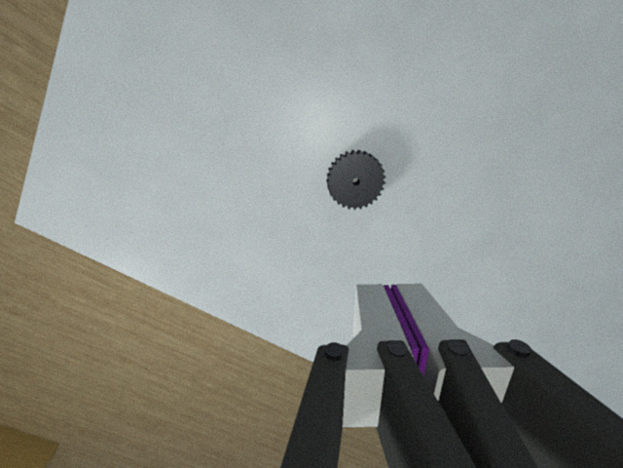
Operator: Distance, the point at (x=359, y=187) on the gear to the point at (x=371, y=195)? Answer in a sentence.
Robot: Going straight from the point at (x=359, y=187) on the gear to the point at (x=371, y=195) covers 14 mm.
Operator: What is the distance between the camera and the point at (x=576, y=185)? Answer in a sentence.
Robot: The point at (x=576, y=185) sits 283 mm from the camera.
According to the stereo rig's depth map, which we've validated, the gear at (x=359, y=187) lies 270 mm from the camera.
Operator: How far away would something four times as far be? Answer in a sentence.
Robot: That comes to 1080 mm.
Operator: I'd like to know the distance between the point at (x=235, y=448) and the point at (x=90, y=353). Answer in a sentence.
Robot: From the point at (x=235, y=448) to the point at (x=90, y=353) it is 1093 mm.
